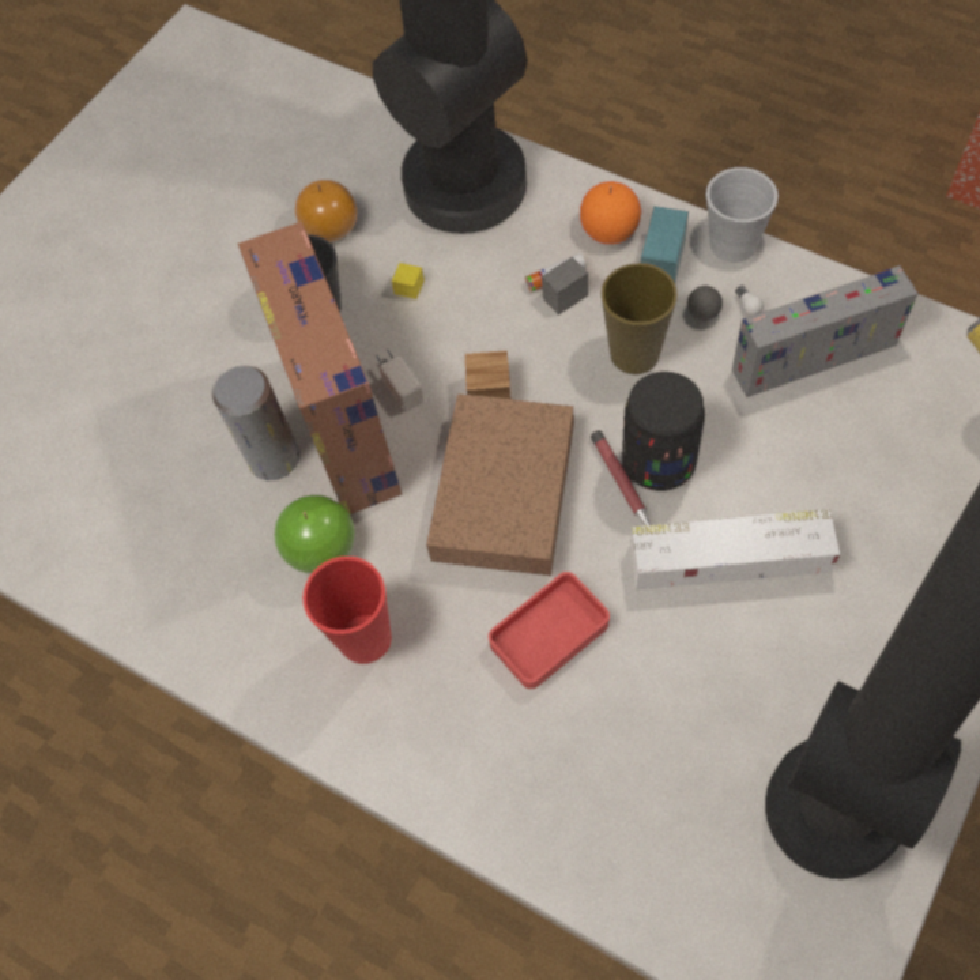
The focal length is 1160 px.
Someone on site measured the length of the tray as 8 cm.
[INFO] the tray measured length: 8 cm
